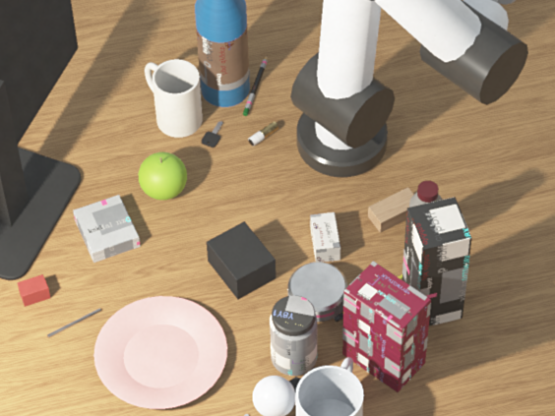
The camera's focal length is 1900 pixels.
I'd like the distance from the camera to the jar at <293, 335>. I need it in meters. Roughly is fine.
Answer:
The depth is 2.6 m.
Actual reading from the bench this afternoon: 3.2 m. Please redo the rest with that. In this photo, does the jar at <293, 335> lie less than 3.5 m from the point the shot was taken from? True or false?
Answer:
True.
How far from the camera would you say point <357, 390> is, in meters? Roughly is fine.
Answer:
Depth: 3.2 m.
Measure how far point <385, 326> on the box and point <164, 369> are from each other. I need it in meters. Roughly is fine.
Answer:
It comes to 0.4 m.
